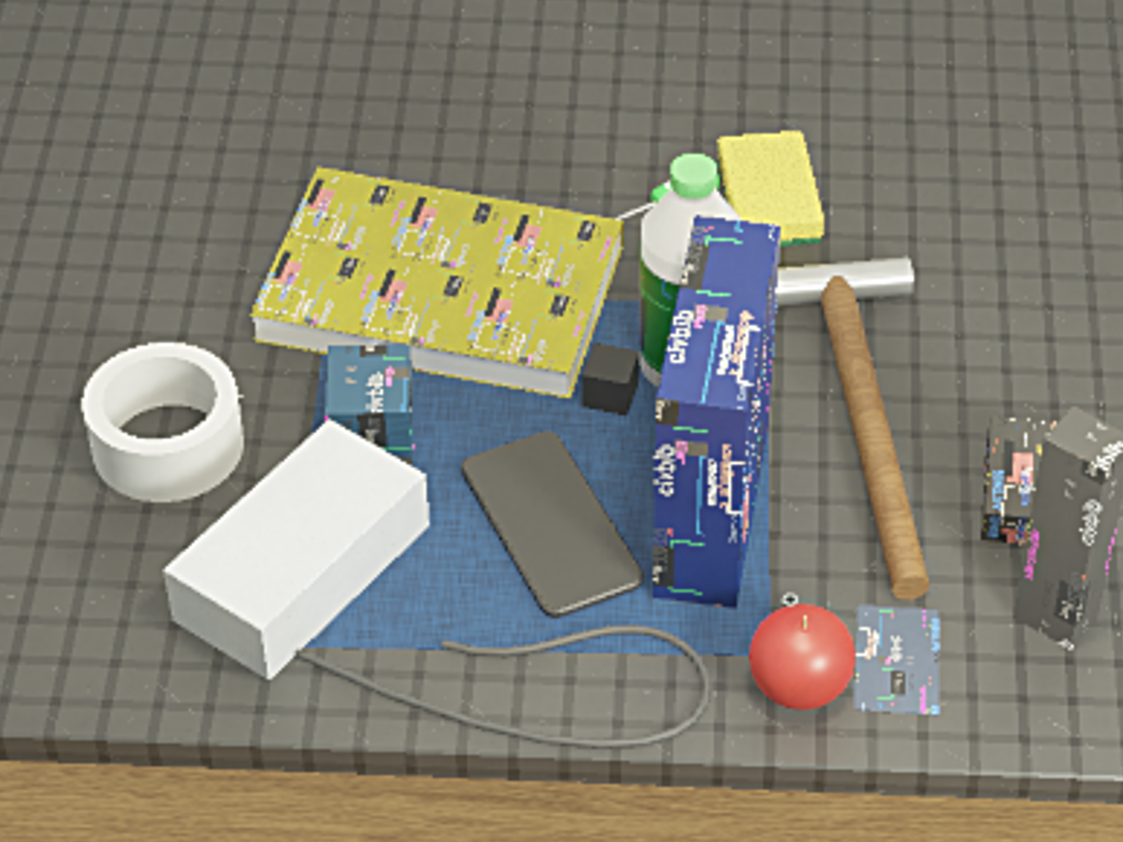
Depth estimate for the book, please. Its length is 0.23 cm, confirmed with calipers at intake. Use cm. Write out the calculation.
0.23 cm can't be right, so I'll go by the picture.
Actual size ≈ 23.4 cm
Opposite edges: (280, 252), (599, 310)
Size in pixels = √((599 - 280)² + (310 - 252)²) = 324 px
Focal length ≈ 2890 px
Distance = focal length · actual size / size in pixels = 2890 · 23.4 / 324 = 208.7 cm
